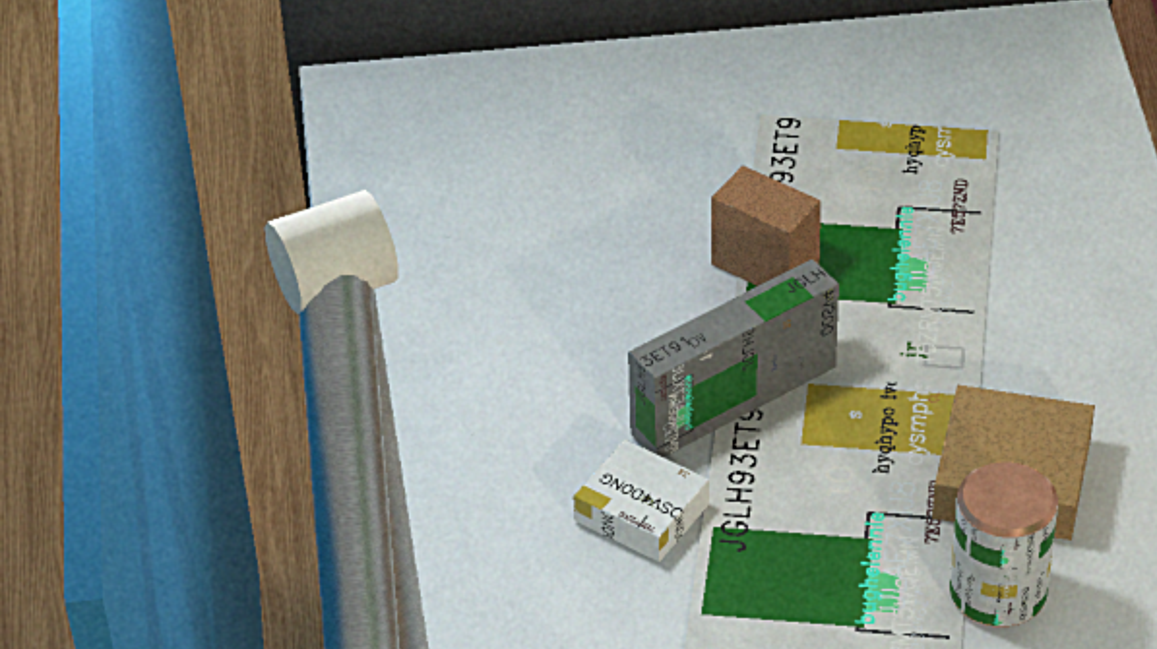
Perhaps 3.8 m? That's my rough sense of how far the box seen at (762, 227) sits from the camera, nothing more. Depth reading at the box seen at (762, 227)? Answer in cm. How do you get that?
True size ≈ 9.8 cm
Endpoints: (711, 208), (819, 256)
Size in pixels = √((819 - 711)² + (256 - 208)²) = 118 px
Focal length ≈ 3310 px
Depth = focal length × true size / size in pixels = 3310 × 9.8 / 118 = 274.9 cm
